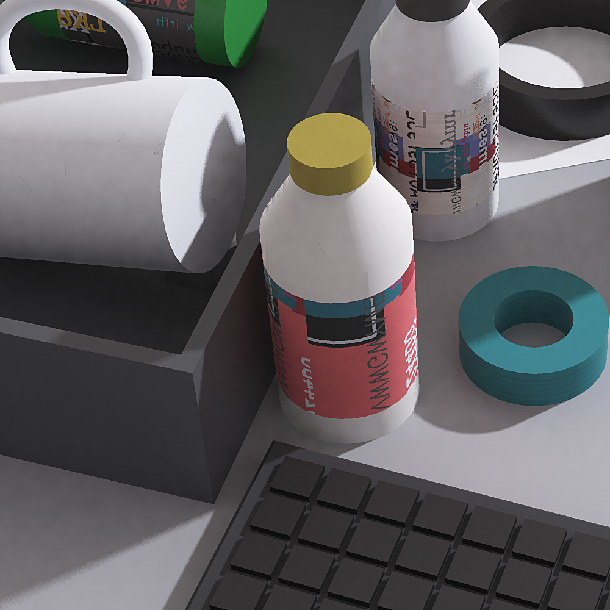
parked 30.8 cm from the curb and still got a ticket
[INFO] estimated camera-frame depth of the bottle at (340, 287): 70.7 cm.
